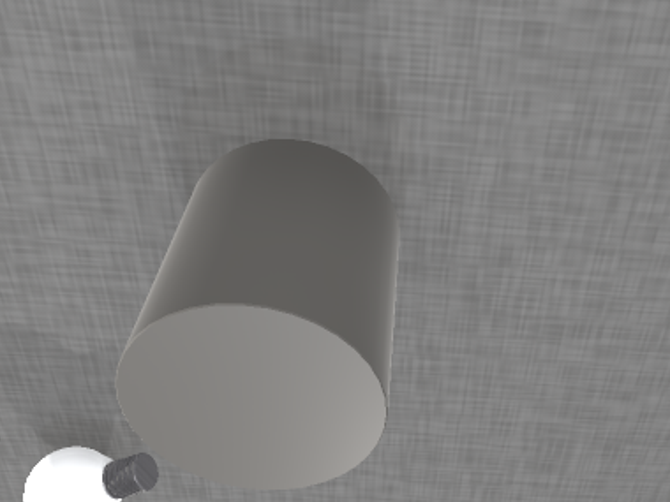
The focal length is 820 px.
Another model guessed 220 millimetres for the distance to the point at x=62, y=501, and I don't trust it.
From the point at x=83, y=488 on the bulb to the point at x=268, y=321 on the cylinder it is 133 millimetres.
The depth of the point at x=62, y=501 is 248 millimetres.
